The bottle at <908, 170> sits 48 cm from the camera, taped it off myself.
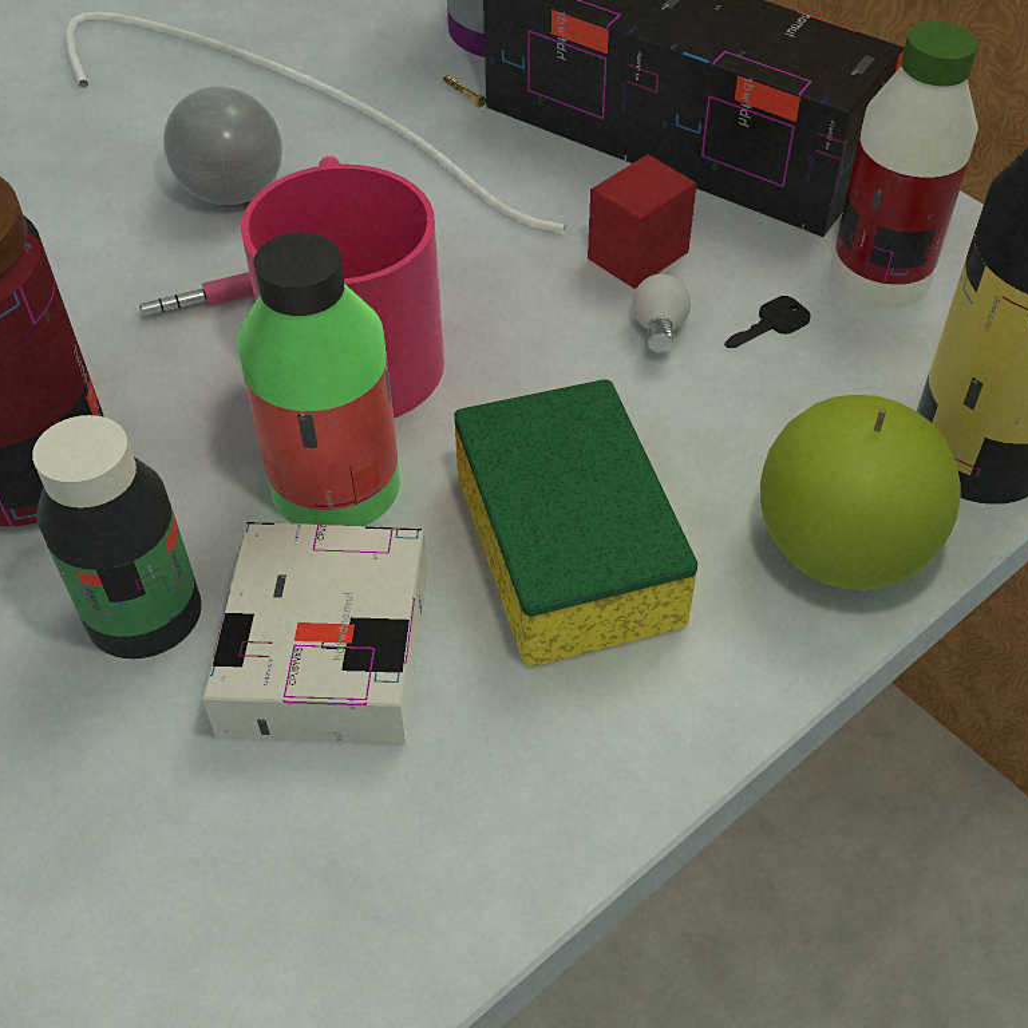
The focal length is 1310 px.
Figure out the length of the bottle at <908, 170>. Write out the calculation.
Distance from the camera ≈ 48.0 cm (from the question)
Endpoints: (867, 304), (950, 23)
Apparent size = √((950 - 867)² + (304 - 23)²) = 293 px
Real size = distance from the camera × apparent size / focal length = 48.0 × 293 / 1310 = 10.7 cm
